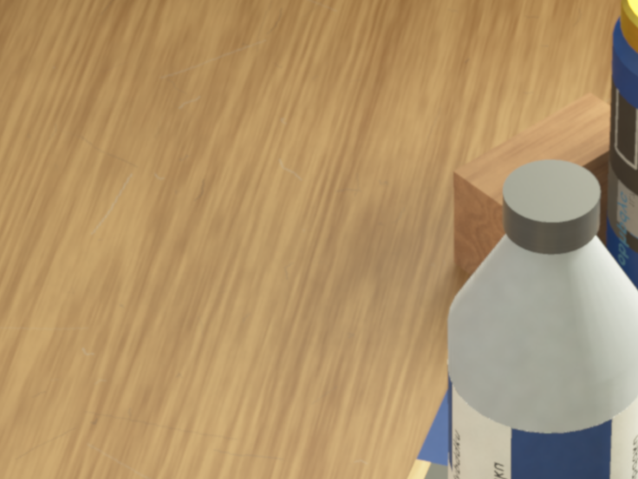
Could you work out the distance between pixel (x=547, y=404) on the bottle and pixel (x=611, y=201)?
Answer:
Somewhere around 8 in.
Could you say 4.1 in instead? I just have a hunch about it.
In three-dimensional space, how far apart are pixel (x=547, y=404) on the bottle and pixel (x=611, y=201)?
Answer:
Close to 8 in.
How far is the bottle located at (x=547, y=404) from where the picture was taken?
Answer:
Maybe 45.8 in.
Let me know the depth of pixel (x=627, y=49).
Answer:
Roughly 51.4 in.
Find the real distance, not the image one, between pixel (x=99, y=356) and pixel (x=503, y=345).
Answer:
Looks like 9.6 in.
